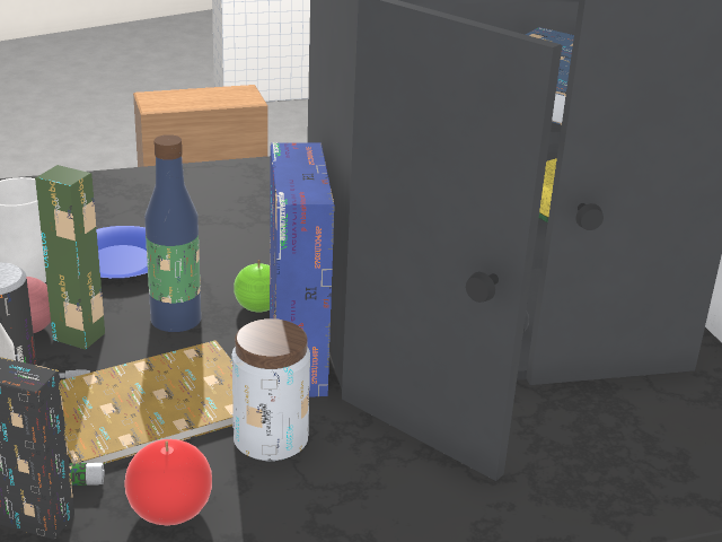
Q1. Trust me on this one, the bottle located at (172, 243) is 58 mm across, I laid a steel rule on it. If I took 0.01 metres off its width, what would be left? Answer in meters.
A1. 0.048

